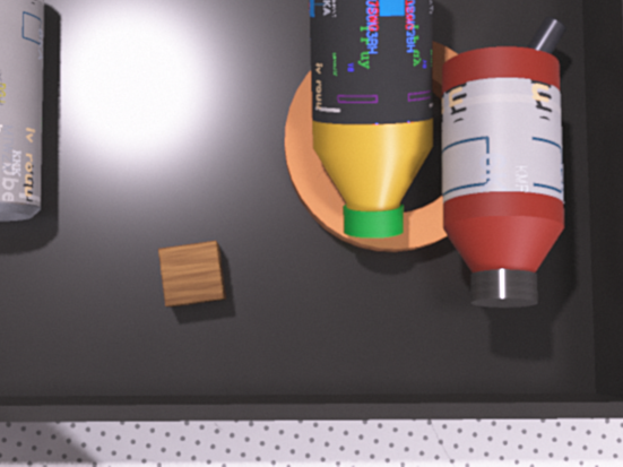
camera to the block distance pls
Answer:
58 cm
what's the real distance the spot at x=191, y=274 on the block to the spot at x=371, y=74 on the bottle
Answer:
14 cm
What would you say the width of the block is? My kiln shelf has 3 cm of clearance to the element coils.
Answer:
3 cm
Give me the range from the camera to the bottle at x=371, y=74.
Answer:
53 cm
